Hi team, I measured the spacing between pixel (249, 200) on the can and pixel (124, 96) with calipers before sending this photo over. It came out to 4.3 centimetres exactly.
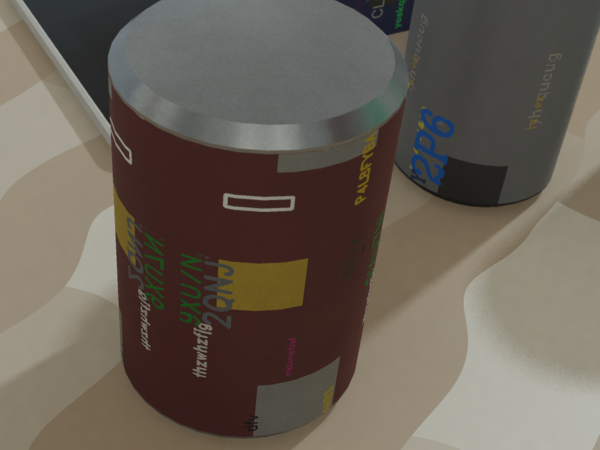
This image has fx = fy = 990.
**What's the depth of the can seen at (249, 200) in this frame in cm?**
26 centimetres

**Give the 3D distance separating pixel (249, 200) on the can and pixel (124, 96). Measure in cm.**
4.3 centimetres

